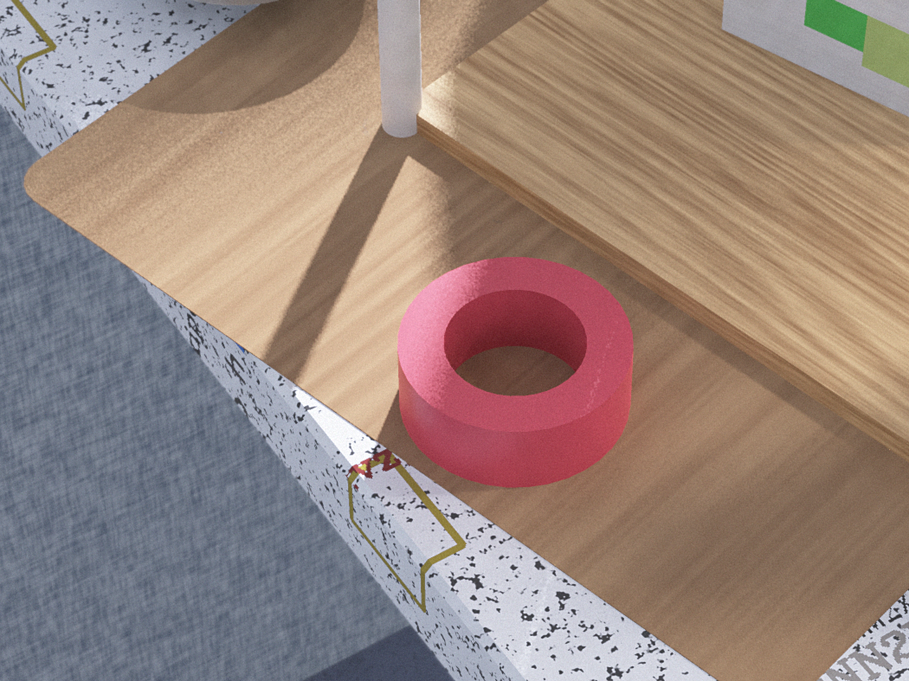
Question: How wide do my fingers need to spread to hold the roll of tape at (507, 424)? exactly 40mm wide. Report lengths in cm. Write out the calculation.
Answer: Real size ~ 4.0 cm (given)
There's nothing to calculate: the width is 4.0 cm.
